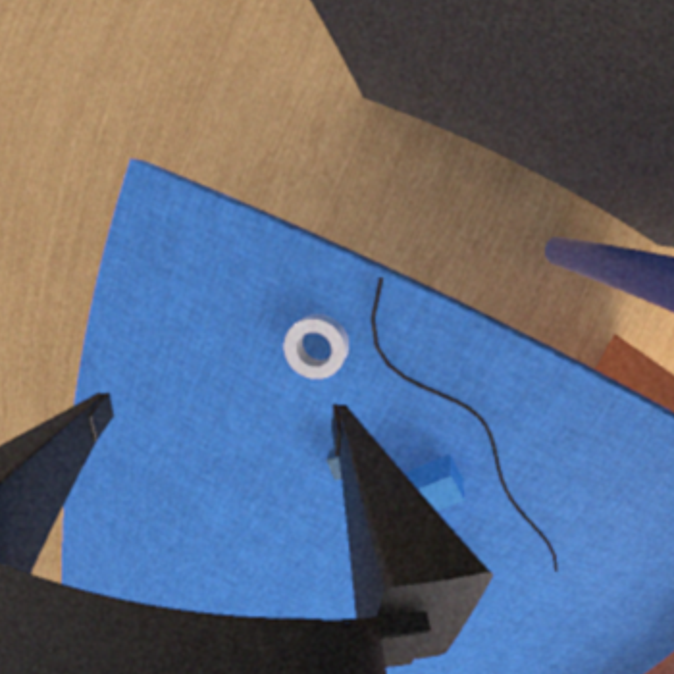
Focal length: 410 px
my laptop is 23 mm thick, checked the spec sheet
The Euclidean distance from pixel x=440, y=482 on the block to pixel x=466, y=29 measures 571 mm.
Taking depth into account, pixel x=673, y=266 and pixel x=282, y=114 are 1181 mm apart.
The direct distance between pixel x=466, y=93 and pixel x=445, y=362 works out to 655 mm.
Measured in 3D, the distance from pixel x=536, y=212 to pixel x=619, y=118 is 688 mm.
